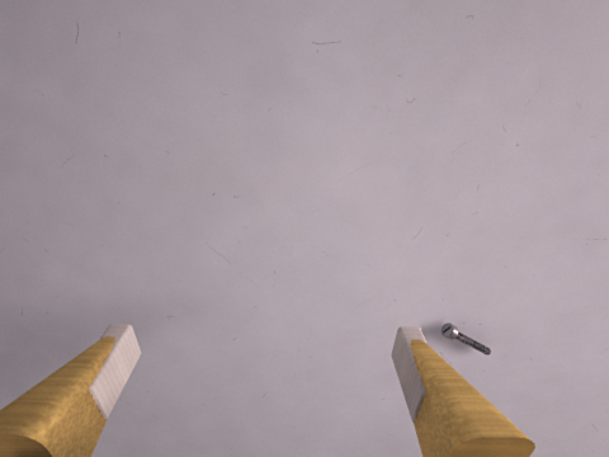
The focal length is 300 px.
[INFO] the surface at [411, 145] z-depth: 5.6 in
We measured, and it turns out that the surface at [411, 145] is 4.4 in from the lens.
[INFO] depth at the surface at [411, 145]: 4.4 in
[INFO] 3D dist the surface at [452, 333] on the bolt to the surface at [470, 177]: 3.1 in
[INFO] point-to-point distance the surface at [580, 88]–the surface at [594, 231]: 2.5 in
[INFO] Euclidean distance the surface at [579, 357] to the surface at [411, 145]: 6.5 in
